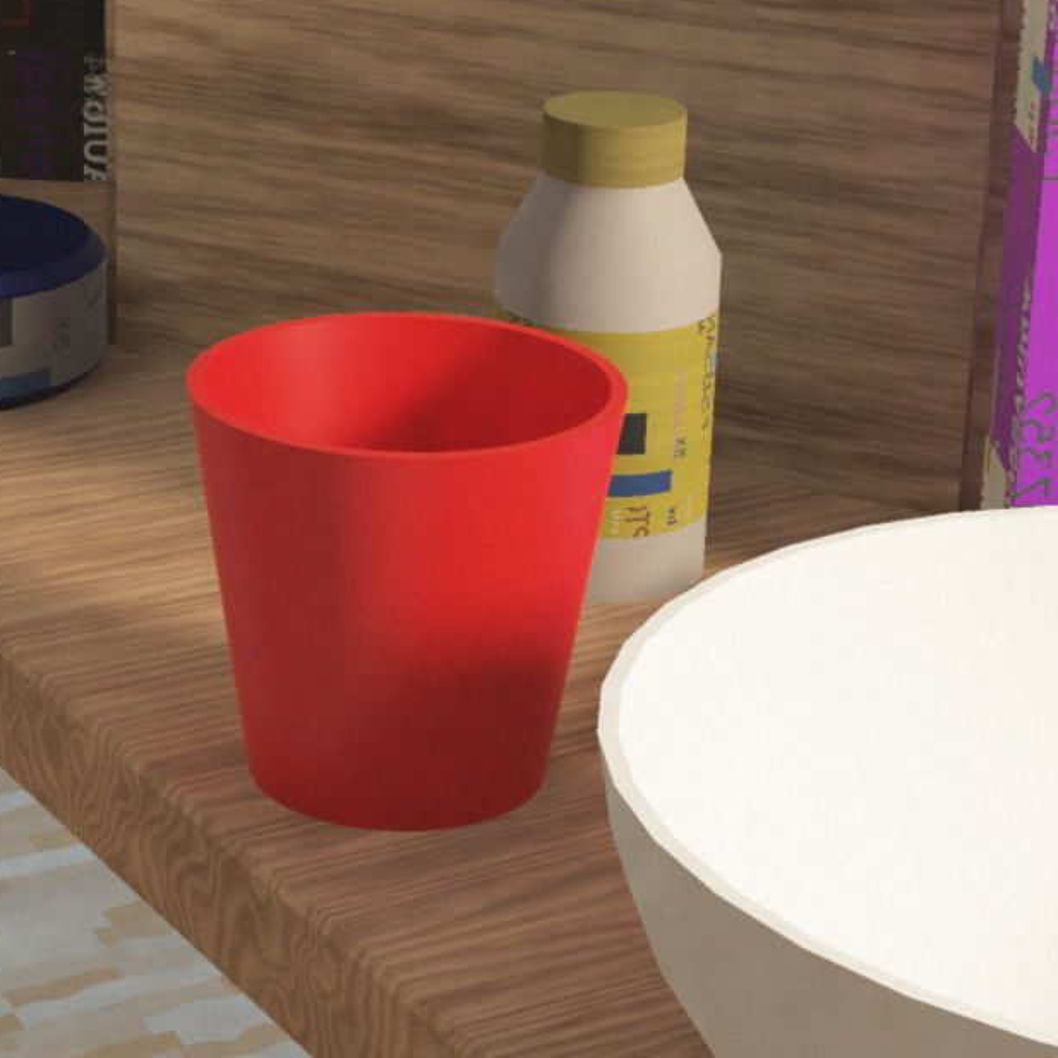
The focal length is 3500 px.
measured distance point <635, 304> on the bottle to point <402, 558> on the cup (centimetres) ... 13
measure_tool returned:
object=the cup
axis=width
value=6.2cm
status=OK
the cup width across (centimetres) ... 6.2
